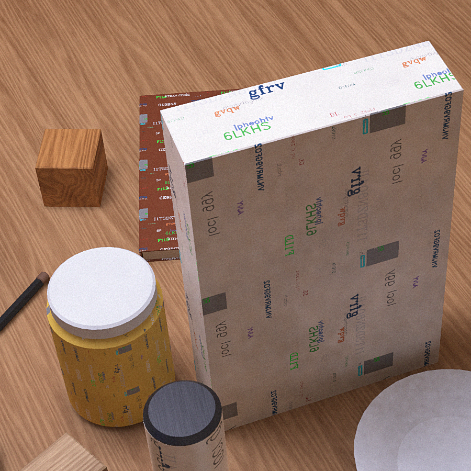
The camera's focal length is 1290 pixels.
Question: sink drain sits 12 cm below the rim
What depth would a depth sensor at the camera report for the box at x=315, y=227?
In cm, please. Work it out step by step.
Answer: Actual size ≈ 19.9 cm
Endpoints: (182, 273), (453, 203)
Apparent size = sqrt((453 - 182)^2 + (273 - 203)^2) = 280 px
Depth = focal length * actual size / apparent size = 1290 * 19.9 / 280 = 91.7 cm
